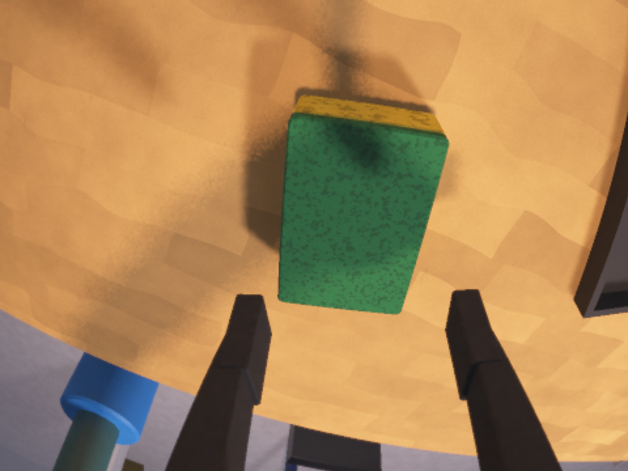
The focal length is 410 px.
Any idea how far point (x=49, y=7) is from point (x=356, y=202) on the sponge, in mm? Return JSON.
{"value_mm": 181}
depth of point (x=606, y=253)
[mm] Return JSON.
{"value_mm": 189}
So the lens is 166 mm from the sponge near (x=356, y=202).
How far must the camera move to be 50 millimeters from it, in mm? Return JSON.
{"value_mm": 116}
